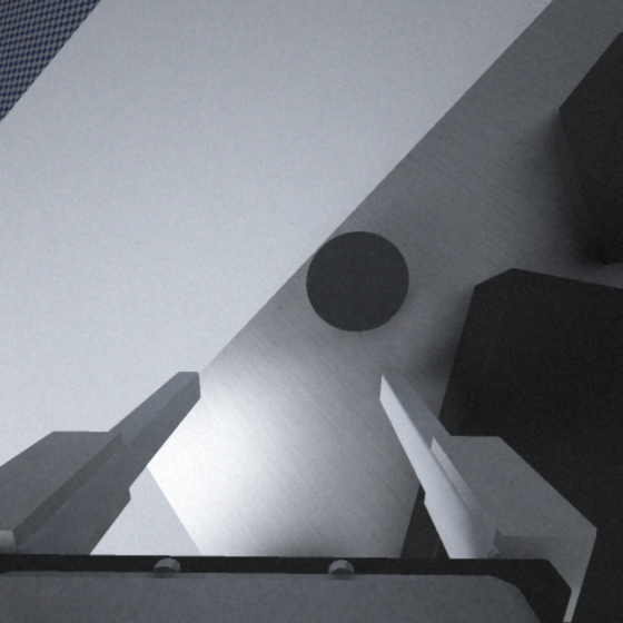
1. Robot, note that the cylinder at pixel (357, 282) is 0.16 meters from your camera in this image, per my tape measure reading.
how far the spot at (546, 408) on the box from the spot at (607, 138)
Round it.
around 0.15 meters
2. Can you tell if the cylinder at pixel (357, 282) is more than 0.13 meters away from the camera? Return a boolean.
true
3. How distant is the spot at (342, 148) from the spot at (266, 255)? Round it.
around 0.1 meters
